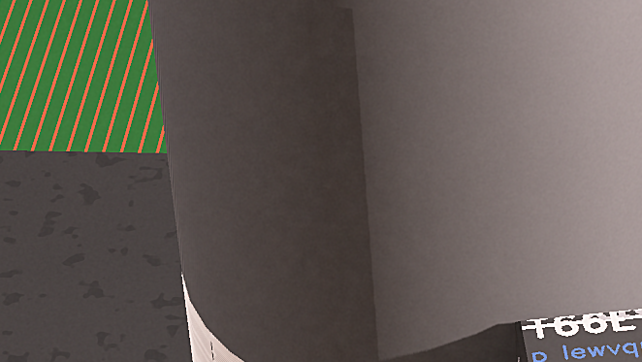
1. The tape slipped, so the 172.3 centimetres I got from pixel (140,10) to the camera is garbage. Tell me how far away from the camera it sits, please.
226.5 centimetres
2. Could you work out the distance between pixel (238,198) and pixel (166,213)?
31.1 centimetres
